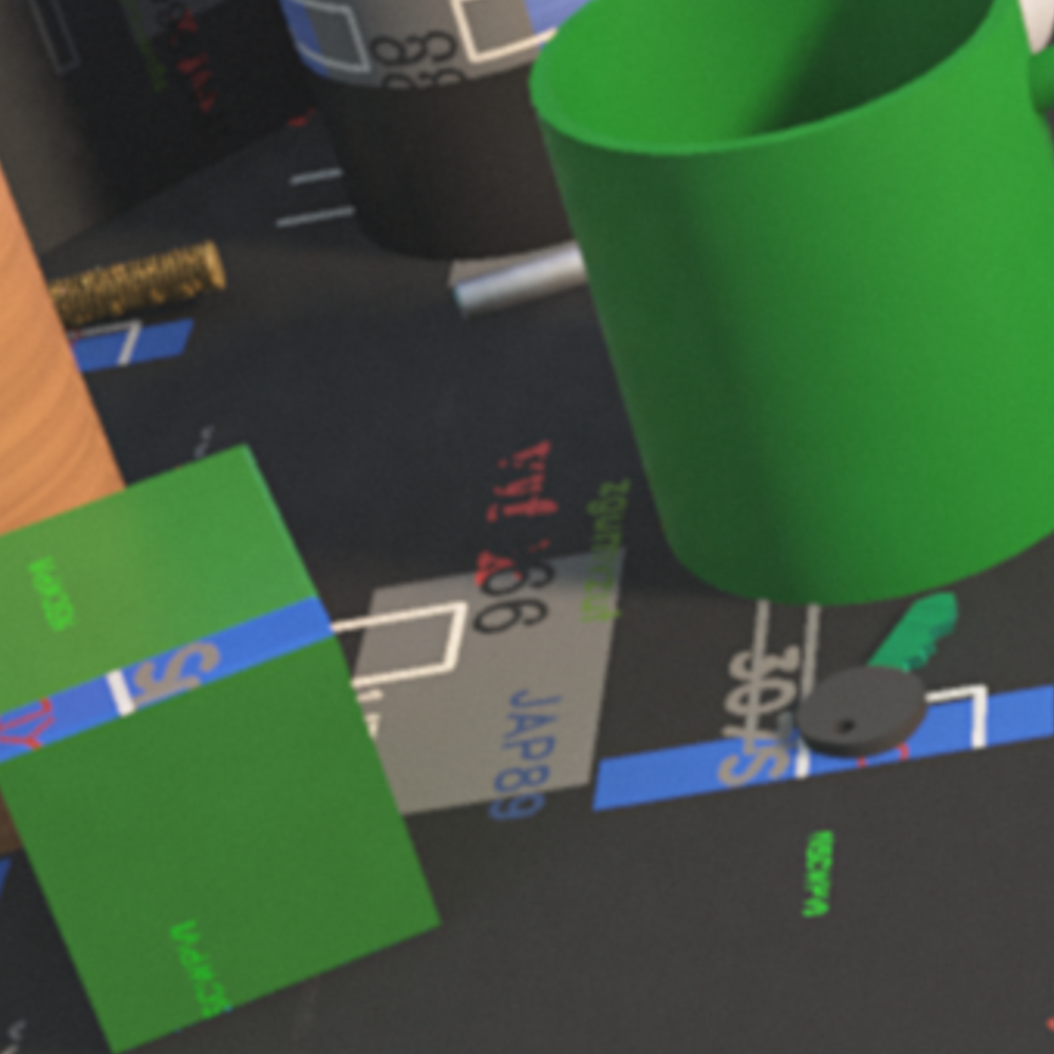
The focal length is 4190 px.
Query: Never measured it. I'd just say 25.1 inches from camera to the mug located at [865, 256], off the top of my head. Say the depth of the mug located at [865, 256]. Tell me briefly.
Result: Looks like 26.4 inches.
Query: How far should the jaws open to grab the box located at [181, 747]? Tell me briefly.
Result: My estimate is 2.1 inches.
